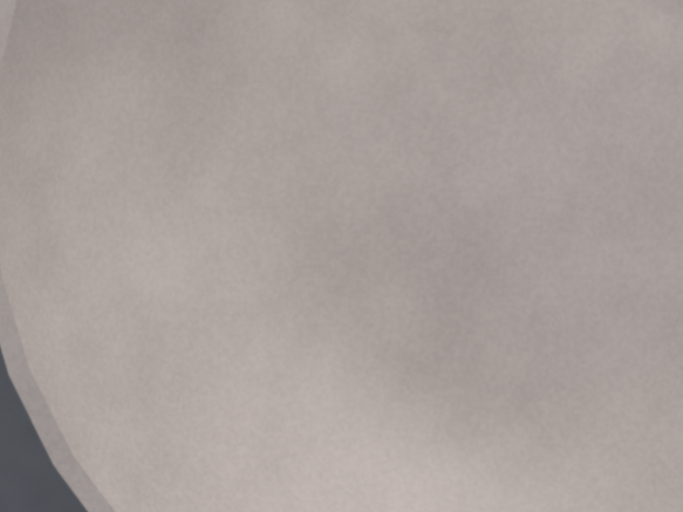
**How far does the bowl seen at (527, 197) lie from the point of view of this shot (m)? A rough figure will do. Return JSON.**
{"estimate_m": 0.34}

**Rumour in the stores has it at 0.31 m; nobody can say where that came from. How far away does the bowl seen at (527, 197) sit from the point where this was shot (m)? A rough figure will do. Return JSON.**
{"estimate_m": 0.34}

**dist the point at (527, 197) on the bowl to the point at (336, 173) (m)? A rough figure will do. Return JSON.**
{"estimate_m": 0.03}

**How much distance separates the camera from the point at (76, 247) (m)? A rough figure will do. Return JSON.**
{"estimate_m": 0.32}

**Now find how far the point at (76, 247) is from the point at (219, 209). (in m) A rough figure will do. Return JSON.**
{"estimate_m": 0.03}

